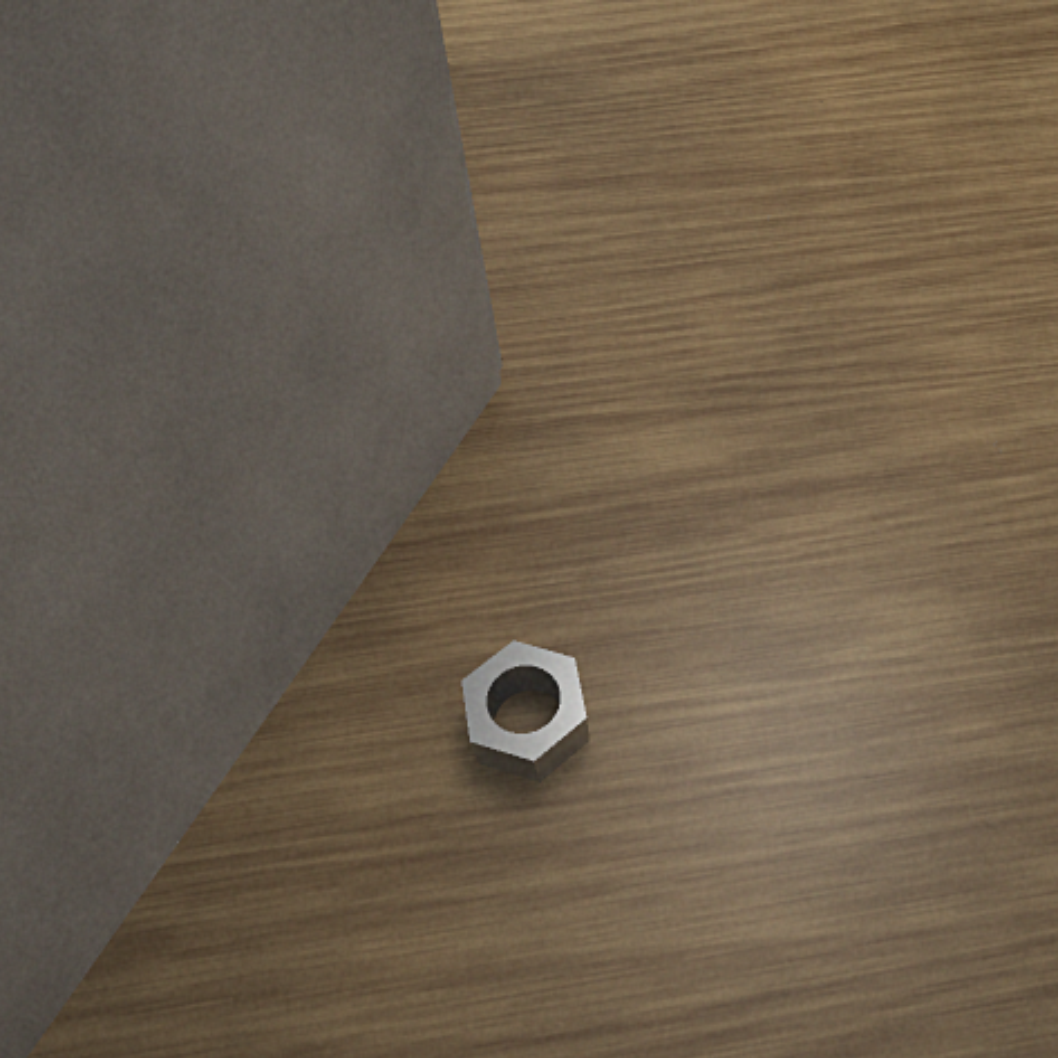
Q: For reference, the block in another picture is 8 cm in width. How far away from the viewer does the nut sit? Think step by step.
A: Actual span ≈ 3.2 cm
Opposite edges: (469, 722), (583, 699)
Span in the image = √((583 − 469)² + (722 − 699)²) = 116 px
Focal length ≈ 1140 px
Depth = focal length × actual span / span in the image = 1140 × 3.2 / 116 = 31.4 cm
